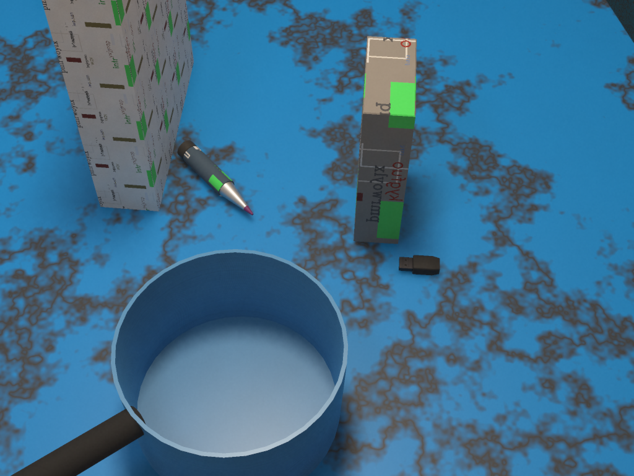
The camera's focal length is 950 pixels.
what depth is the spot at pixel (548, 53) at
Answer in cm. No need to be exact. About 100 centimetres
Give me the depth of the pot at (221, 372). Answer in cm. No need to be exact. About 77 centimetres
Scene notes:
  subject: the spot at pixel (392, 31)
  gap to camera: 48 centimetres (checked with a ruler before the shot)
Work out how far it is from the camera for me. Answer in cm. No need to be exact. 48 centimetres
